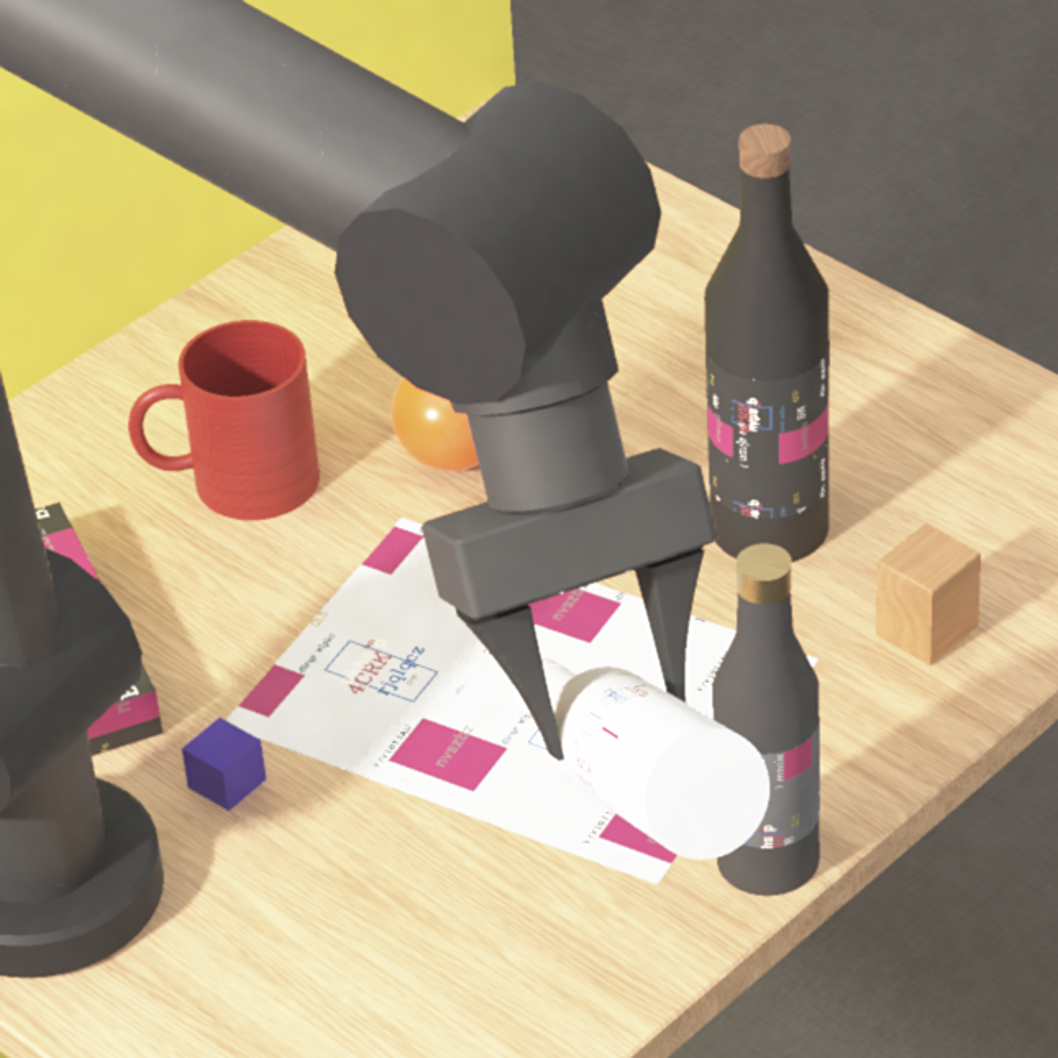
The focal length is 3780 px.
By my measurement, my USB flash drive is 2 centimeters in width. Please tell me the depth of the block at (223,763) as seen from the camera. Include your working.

True size: about 5.0 cm
Edges: (193, 790), (255, 737)
Size in pixels = sqrt((255 - 193)^2 + (790 - 737)^2) = 82 px
Depth = focal length * true size / size in pixels = 3780 * 5.0 / 82 = 230.5 cm
